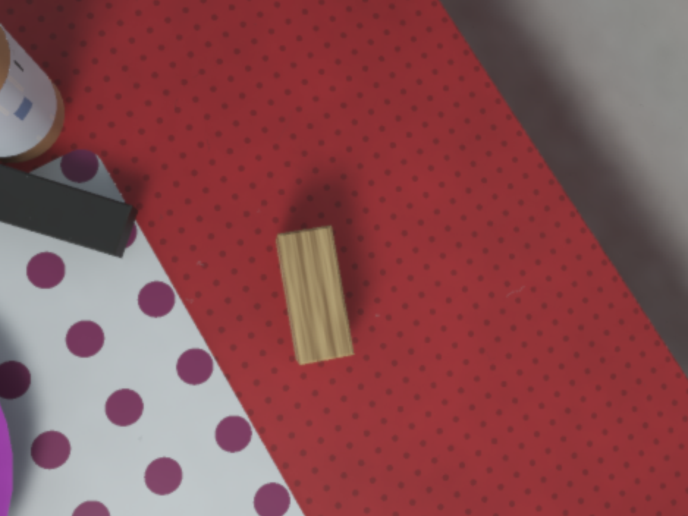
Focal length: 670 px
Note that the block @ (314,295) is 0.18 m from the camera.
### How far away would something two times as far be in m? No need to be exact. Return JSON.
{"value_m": 0.36}

